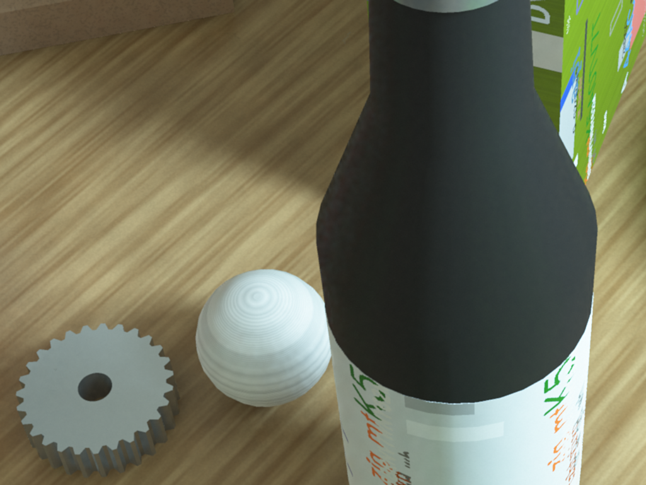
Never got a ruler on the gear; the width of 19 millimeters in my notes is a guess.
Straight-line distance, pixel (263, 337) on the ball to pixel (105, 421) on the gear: 54 millimeters.
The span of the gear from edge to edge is 45 millimeters.
